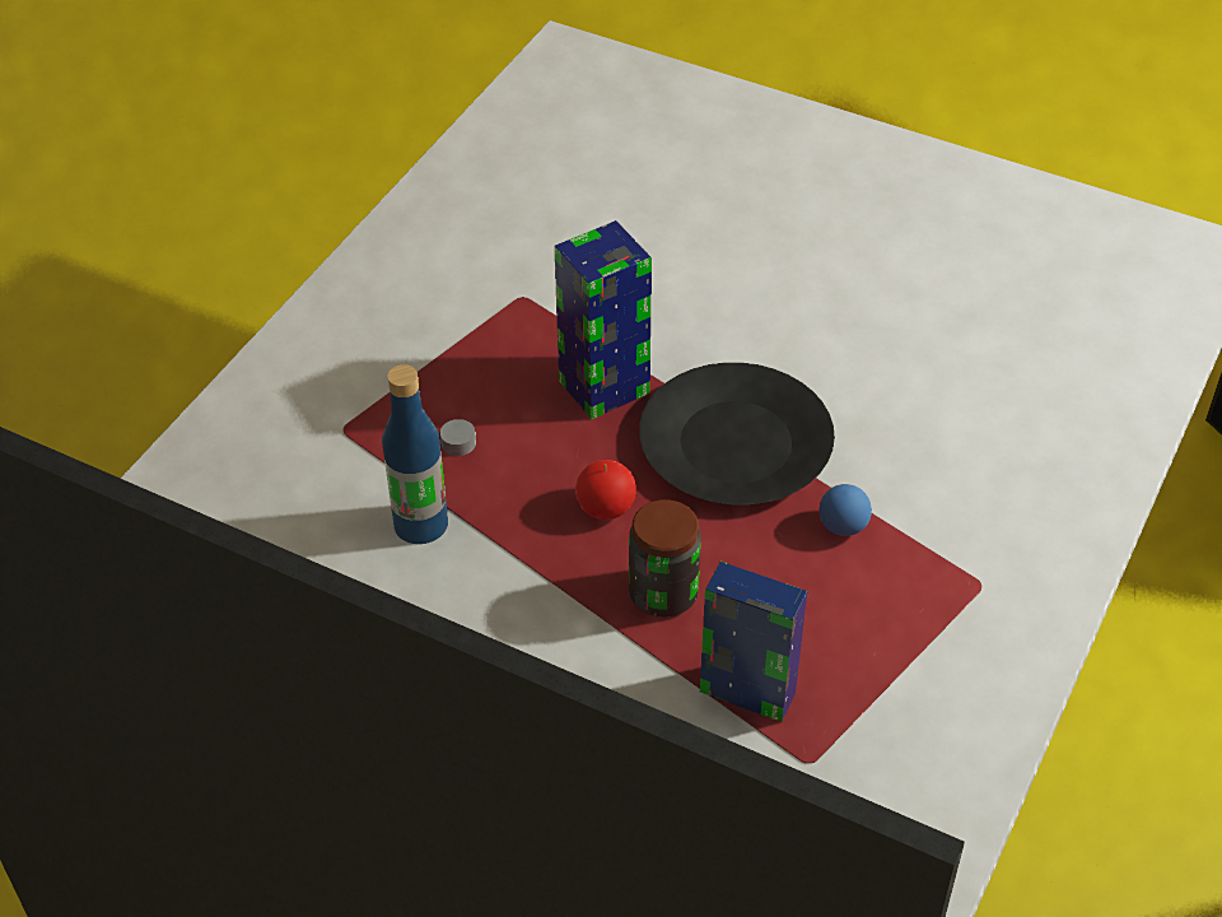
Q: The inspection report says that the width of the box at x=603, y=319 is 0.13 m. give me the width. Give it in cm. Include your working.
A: Real size ≈ 13.0 cm, as given
No estimate is needed, so the answer is 13.0 cm.
